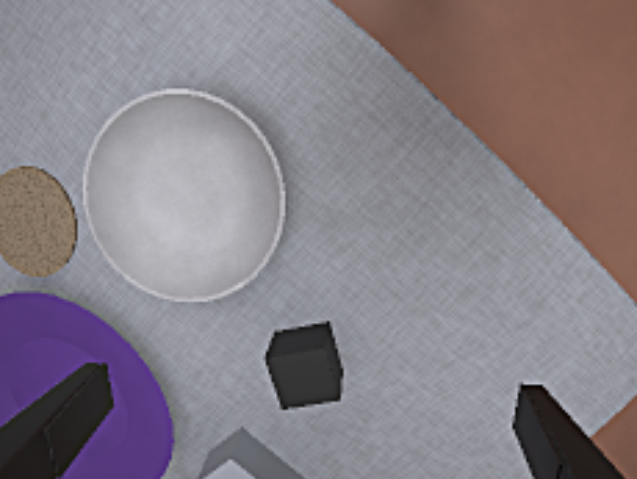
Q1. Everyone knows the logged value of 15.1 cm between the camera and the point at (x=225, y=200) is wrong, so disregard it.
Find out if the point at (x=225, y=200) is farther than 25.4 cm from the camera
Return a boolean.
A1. true

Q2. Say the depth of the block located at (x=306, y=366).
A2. 36.4 cm

